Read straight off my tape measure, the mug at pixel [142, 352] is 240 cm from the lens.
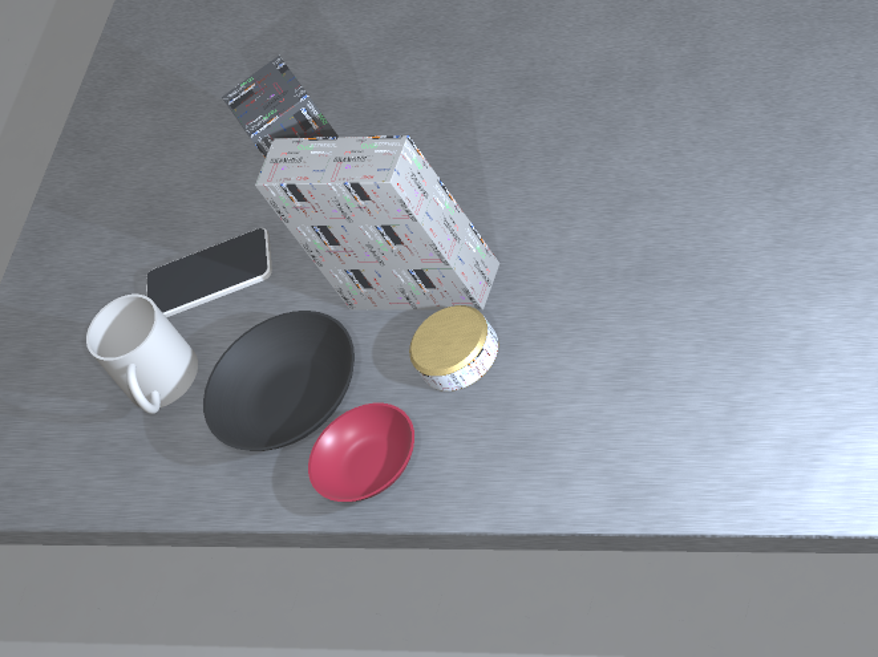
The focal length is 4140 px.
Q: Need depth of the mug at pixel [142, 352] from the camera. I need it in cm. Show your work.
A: Distance from the camera ≈ 240.0 cm (your figure)
So the depth is 240.0 cm.
